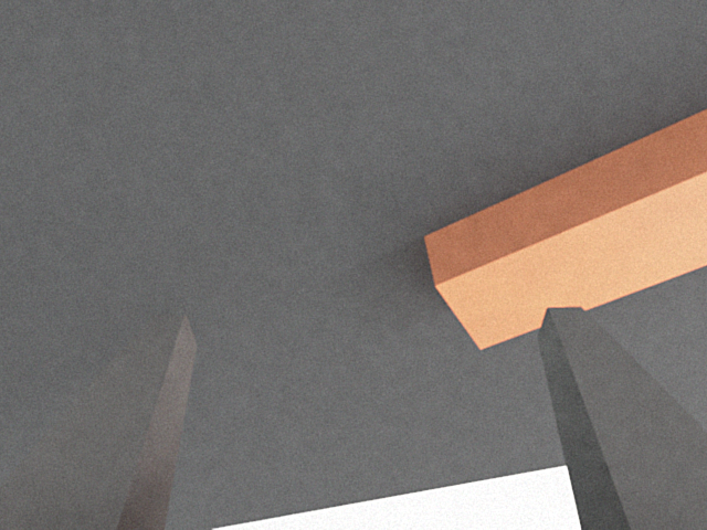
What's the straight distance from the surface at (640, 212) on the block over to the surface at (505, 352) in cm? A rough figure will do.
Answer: 8
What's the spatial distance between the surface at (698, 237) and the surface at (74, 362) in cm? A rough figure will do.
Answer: 19
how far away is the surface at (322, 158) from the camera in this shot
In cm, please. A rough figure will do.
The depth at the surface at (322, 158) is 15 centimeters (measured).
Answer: 15
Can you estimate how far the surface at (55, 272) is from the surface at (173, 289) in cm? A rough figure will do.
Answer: 3
